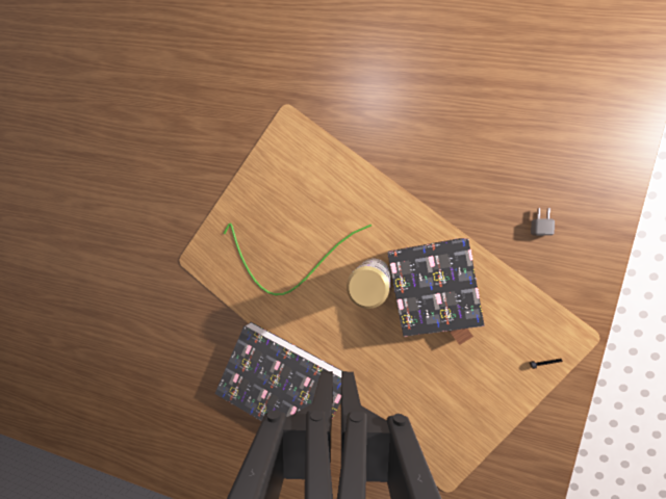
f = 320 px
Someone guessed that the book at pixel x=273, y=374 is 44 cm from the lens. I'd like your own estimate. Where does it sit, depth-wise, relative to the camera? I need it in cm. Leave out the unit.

54

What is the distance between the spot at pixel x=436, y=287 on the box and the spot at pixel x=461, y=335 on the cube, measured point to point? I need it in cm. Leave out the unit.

9.2

